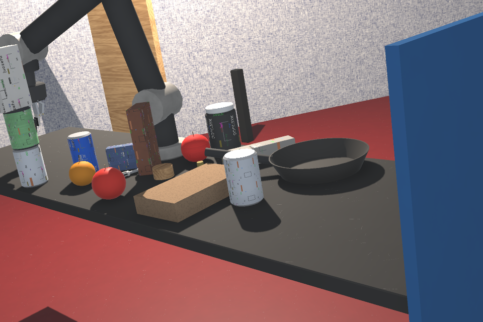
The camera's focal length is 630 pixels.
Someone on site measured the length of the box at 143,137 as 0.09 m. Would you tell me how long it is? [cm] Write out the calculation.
True size ≈ 9.0 cm (given)
There's nothing to calculate: the length is 9.0 cm.
